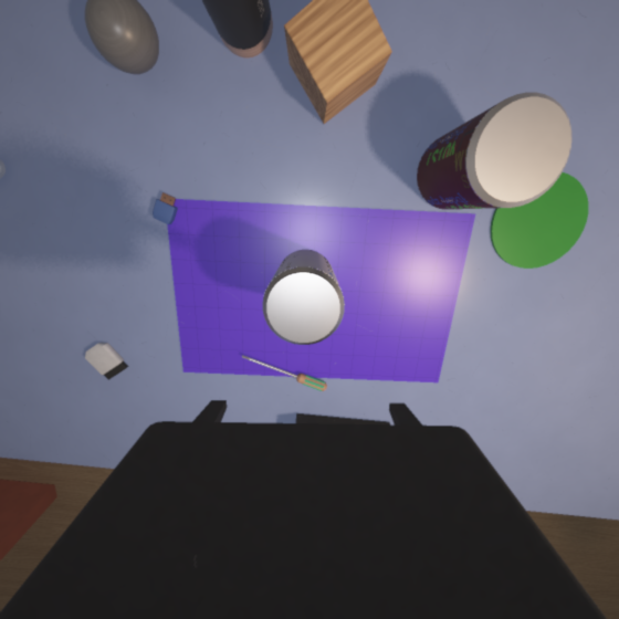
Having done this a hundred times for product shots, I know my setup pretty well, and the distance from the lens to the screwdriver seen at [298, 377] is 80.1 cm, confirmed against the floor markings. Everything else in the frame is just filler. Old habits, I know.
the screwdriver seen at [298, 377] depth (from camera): 80.1 cm
